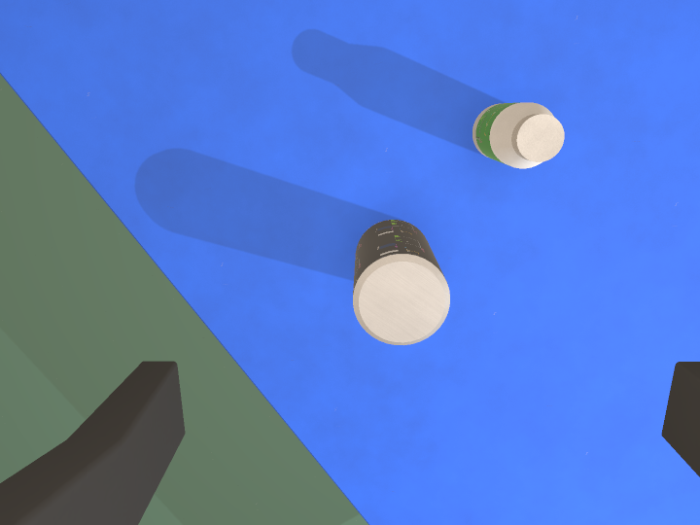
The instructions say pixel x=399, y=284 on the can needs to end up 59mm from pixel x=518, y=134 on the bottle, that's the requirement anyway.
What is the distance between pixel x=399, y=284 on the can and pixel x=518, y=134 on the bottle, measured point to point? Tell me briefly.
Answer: The distance is about 123mm.
